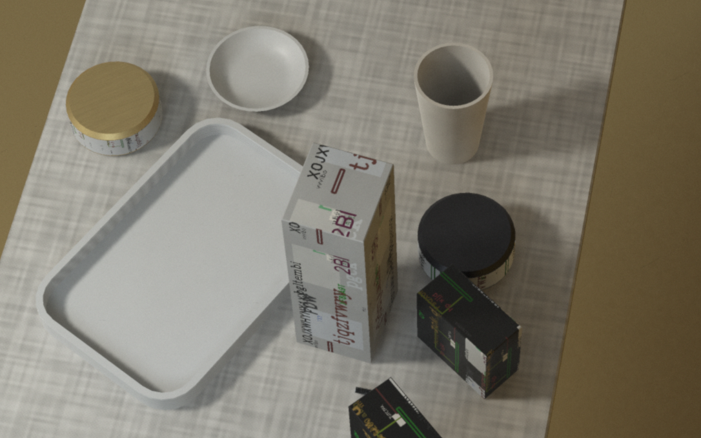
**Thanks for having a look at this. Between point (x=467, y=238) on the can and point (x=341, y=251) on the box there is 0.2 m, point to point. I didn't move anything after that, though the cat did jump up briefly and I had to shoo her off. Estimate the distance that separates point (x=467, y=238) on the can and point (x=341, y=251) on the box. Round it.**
0.2 m

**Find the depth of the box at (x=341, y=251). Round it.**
~1.6 m

